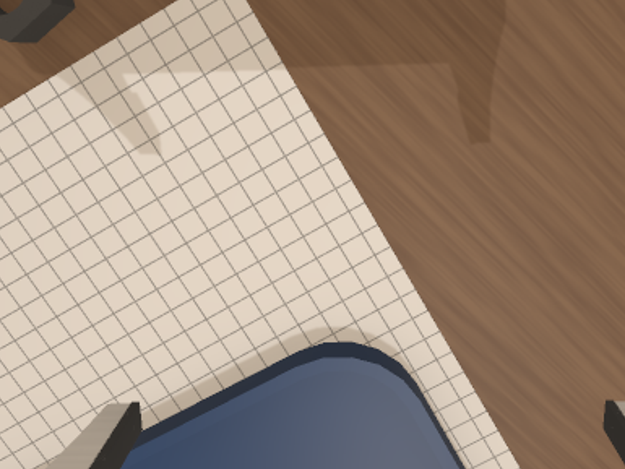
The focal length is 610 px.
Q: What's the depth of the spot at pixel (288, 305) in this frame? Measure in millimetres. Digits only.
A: 231
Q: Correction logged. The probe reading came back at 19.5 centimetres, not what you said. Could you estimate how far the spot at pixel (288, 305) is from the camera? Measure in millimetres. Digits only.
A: 195
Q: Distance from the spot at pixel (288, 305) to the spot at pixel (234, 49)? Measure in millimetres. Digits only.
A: 79
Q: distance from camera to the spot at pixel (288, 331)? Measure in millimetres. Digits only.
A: 197
